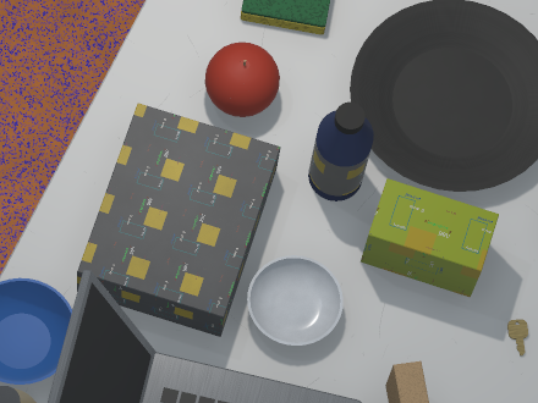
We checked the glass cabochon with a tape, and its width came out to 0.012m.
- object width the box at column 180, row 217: 0.16m
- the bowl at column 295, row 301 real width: 0.1m
